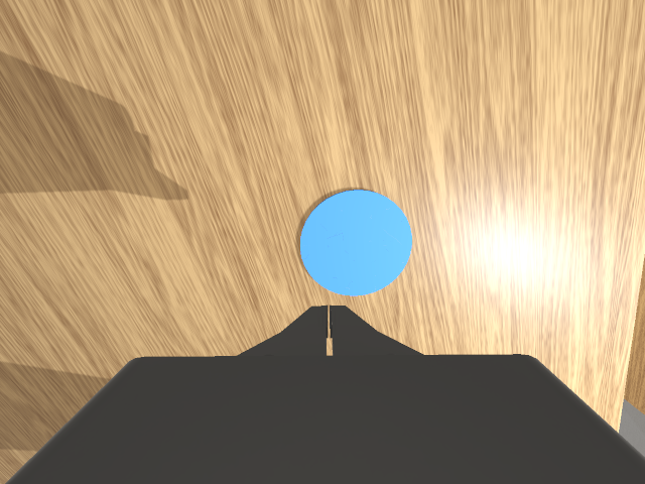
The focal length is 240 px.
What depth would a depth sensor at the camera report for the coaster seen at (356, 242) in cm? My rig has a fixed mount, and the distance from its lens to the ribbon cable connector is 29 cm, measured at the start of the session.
around 21.8 cm

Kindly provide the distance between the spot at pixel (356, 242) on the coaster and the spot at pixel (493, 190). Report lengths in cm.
around 12.4 cm

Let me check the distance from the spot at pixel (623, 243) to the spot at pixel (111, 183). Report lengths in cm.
around 45.4 cm

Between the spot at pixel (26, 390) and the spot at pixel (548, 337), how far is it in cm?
around 57.6 cm

